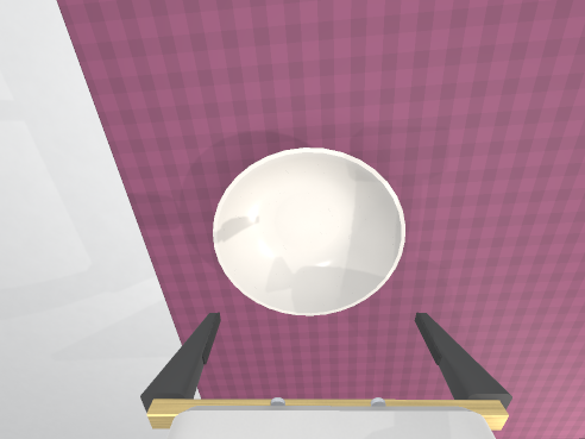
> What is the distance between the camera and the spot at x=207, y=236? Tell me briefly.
About 25.7 cm from the camera.
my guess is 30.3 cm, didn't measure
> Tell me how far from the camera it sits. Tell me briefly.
Around 25.7 cm.
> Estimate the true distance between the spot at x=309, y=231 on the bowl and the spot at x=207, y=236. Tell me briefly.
Around 9.6 cm, point to point.
